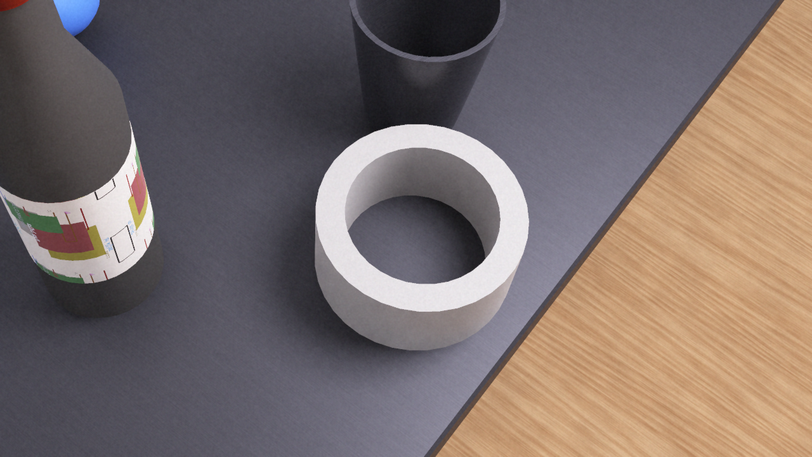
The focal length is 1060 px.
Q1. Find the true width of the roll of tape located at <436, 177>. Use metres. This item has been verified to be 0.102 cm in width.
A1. Roughly 0.102 metres. The 0.102 cm figure must have the wrong number or unit.

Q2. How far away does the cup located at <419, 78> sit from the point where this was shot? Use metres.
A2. roughly 0.518 metres

